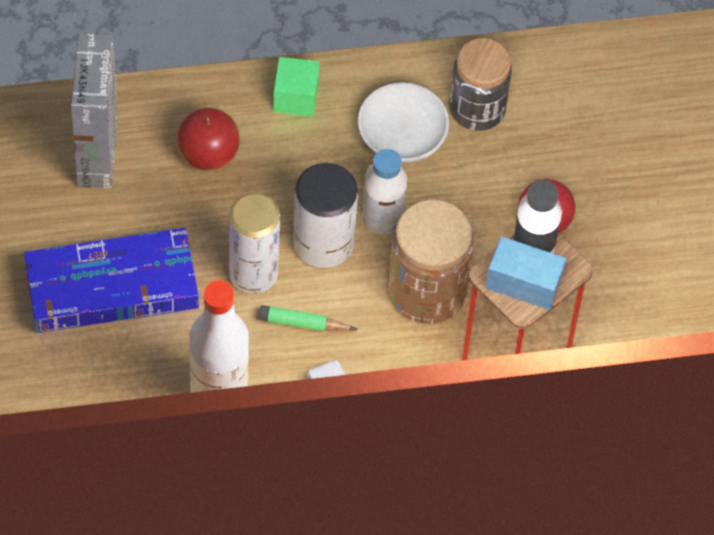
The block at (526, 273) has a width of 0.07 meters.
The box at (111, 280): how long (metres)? 0.17 meters
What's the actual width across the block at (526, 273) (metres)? 0.07 meters
